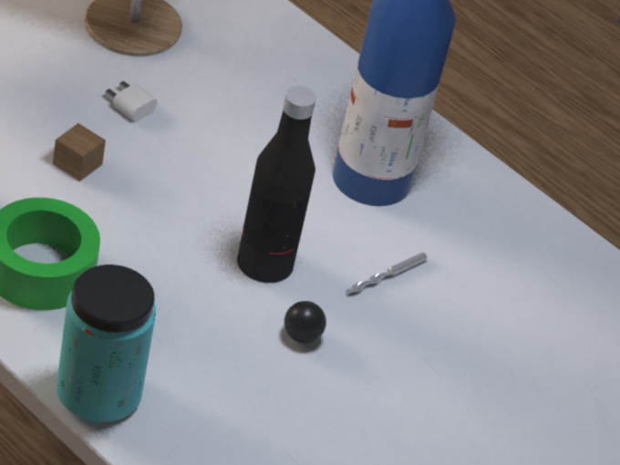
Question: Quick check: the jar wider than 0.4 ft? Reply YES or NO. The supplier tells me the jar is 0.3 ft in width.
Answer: NO

